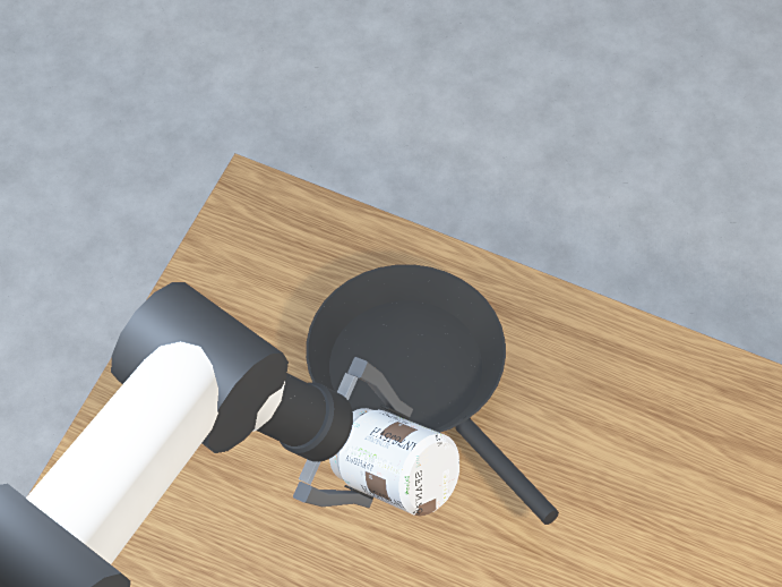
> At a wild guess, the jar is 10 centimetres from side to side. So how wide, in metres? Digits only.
0.11
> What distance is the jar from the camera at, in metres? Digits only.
2.04
